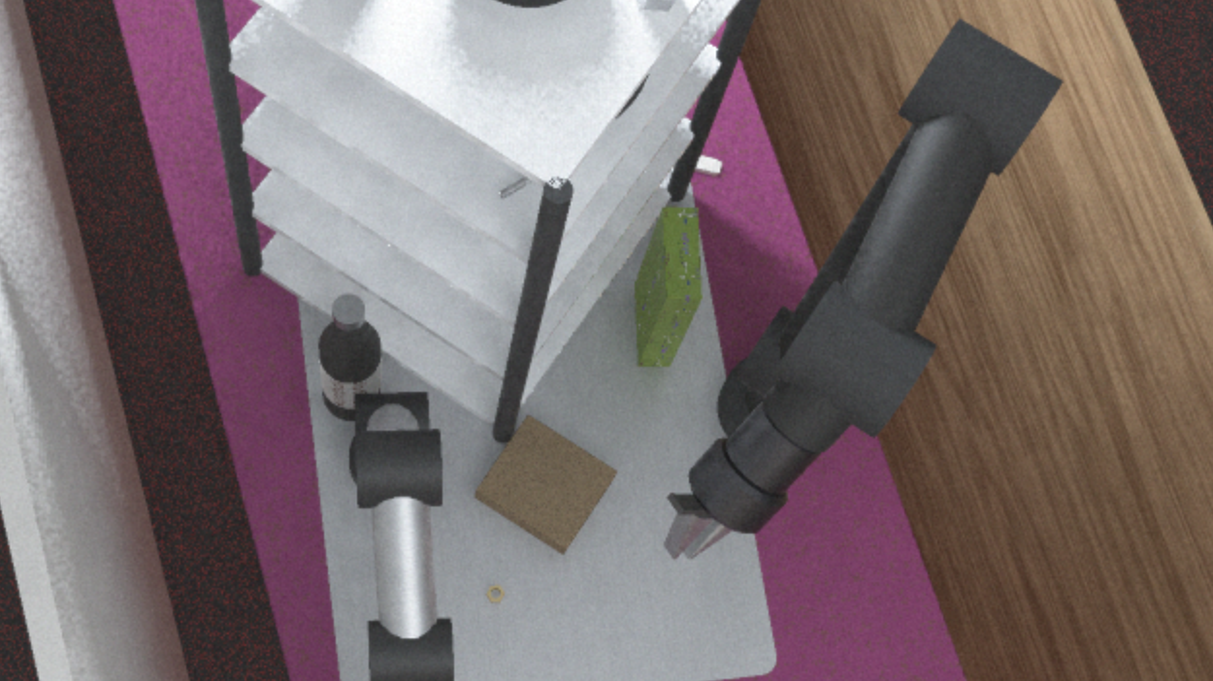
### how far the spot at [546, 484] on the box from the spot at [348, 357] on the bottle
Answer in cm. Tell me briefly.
~25 cm

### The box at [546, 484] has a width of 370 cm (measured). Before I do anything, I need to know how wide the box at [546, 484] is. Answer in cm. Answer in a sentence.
370 cm can't be right. It looks like about 11 cm.

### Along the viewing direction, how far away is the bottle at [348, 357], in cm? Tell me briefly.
163 cm, roughly.

